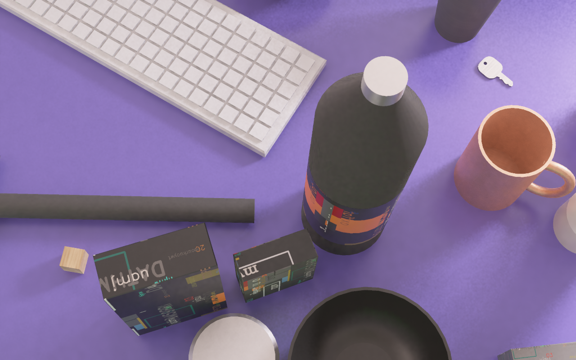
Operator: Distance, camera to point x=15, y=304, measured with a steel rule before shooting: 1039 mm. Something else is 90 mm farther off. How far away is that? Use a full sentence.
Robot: That comes to 1129 mm.
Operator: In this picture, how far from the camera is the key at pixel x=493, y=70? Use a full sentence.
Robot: Seen from the camera, the key at pixel x=493, y=70 lies at a depth of 1169 mm.
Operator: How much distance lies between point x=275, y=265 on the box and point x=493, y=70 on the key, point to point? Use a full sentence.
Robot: The distance from point x=275, y=265 on the box to point x=493, y=70 on the key is 466 mm.
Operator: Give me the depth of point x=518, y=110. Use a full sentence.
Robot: Measured from the camera, point x=518, y=110 is 1008 mm away.
